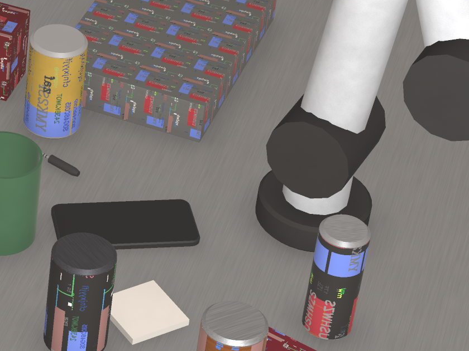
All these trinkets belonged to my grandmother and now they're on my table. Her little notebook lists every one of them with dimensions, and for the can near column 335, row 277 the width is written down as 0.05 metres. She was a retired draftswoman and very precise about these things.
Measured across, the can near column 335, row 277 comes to 0.05 metres.
